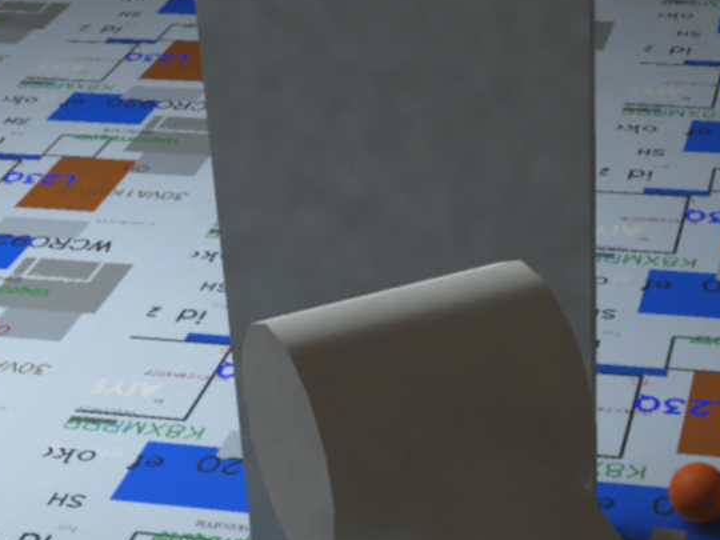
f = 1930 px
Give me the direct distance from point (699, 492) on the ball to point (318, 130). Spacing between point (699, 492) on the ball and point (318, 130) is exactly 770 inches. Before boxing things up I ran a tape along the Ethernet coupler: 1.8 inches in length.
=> About 19.8 inches, going by the photo. Is 770 inches a typo?
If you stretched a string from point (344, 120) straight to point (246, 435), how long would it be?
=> 8.4 inches
